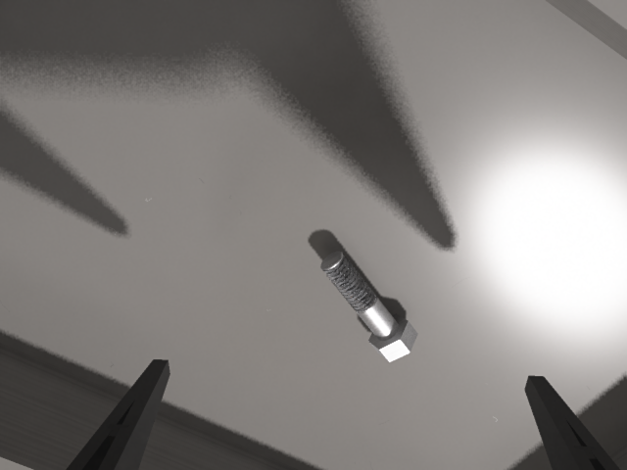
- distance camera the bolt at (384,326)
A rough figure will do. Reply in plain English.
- The bolt at (384,326) has a depth from the camera of 0.16 meters.
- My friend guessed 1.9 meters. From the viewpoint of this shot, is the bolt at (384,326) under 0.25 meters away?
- Yes.
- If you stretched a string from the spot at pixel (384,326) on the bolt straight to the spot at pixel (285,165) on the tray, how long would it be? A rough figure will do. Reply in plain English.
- A straight line from the spot at pixel (384,326) on the bolt to the spot at pixel (285,165) on the tray would be 0.06 meters long.
